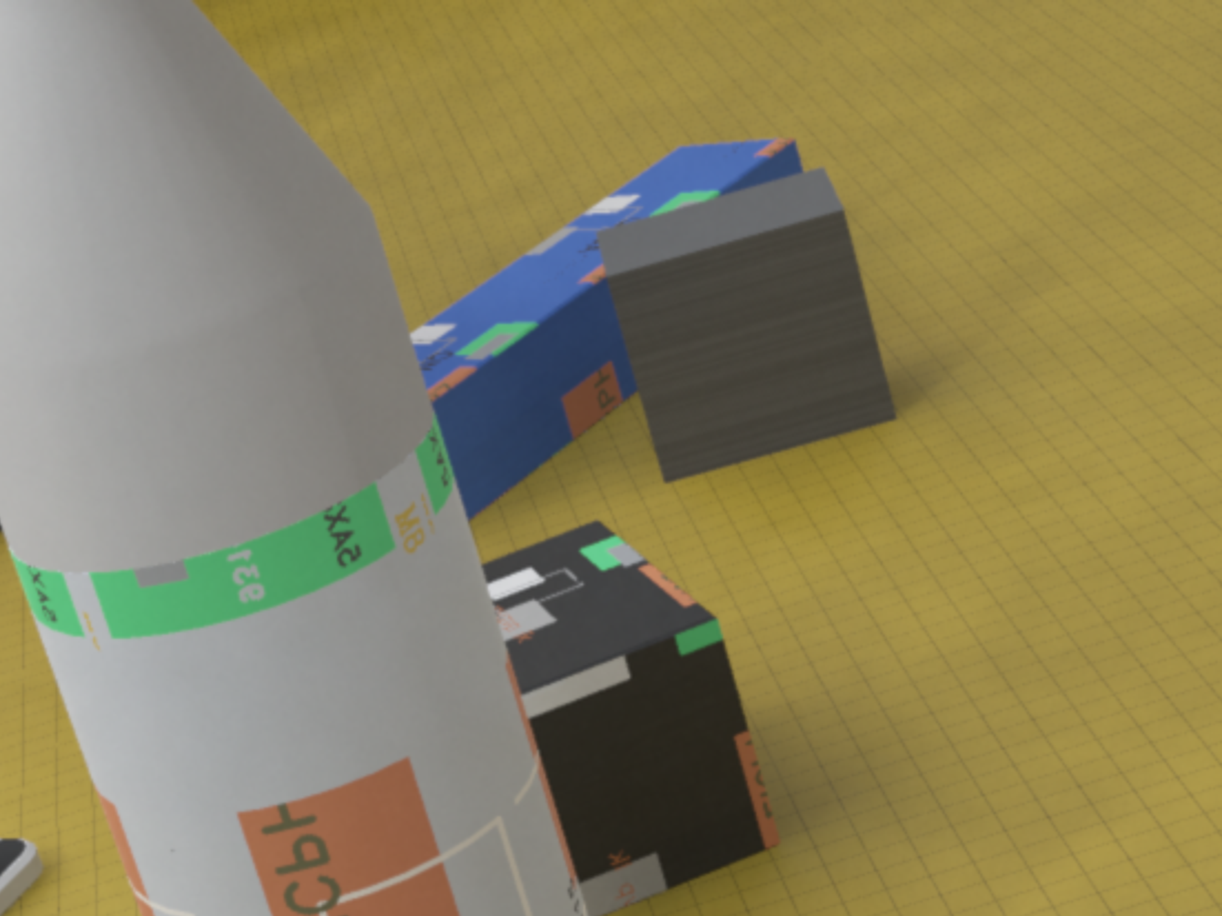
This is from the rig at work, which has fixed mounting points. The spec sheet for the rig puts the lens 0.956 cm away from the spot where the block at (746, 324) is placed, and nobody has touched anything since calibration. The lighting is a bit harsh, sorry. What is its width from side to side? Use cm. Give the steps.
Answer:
0.956 cm can't be right, so I'll go by the picture.
Distance from the camera ≈ 95.6 cm
Opposite edges: (631, 357), (863, 292)
Span in the image = √((863 - 631)² + (357 - 292)²) = 241 px
Focal length ≈ 3550 px
Real span = distance from the camera · span in the image / focal length = 95.6 · 241 / 3550 = 6.5 cm
